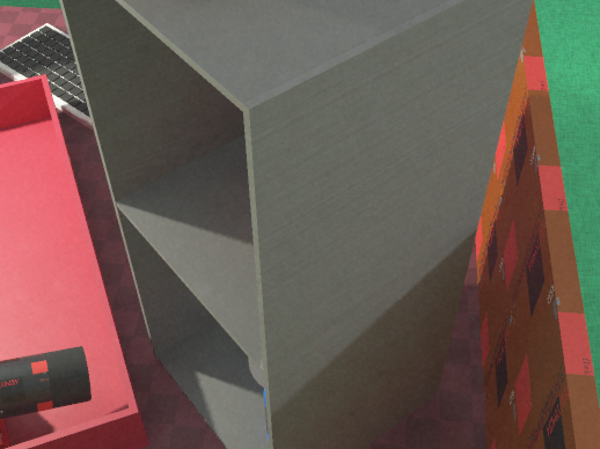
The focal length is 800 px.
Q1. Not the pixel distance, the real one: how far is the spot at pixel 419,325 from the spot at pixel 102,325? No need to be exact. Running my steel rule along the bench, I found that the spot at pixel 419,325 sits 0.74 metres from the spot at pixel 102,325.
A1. From what you told me, 0.74 metres.

